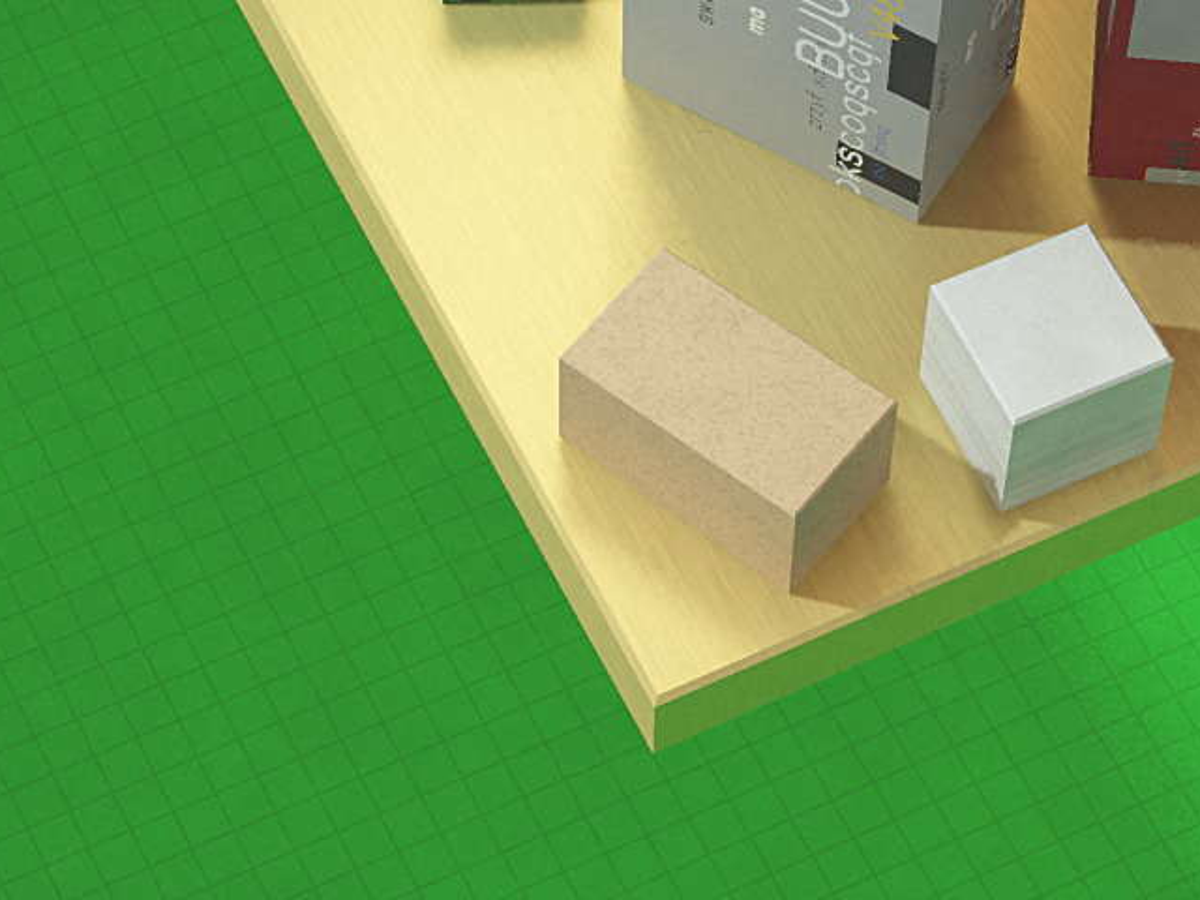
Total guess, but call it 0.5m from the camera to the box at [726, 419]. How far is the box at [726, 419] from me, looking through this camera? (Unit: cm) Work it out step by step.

Real size ≈ 8.7 cm
Edge pixels: (590, 325), (861, 510)
Size in pixels = √((861 − 590)² + (510 − 325)²) = 328 px
Focal length ≈ 4930 px
Distance from the camera = focal length × real size / size in pixels = 4930 × 8.7 / 328 = 130.8 cm
